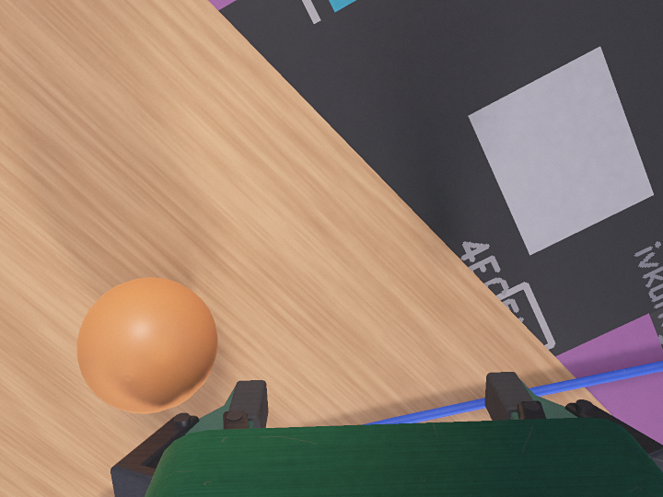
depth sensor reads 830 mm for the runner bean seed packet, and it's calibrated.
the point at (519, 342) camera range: 206 mm.
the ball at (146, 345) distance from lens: 158 mm.
